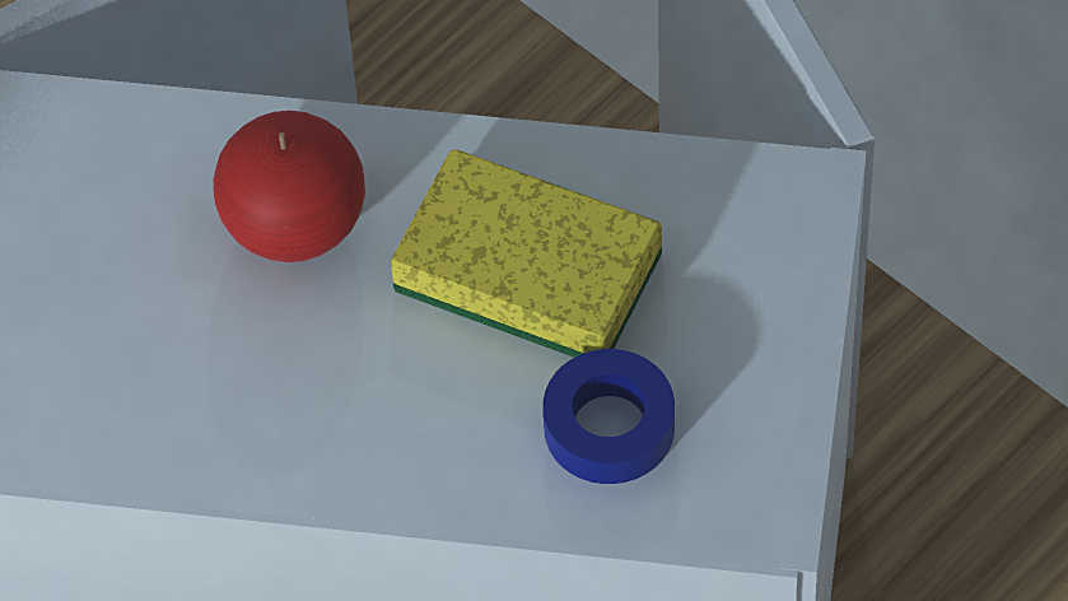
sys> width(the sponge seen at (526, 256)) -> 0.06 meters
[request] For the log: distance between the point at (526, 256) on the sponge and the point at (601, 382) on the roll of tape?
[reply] Approximately 0.06 meters.
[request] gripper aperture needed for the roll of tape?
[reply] Approximately 0.05 meters.
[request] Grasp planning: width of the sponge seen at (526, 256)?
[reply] 0.06 meters.
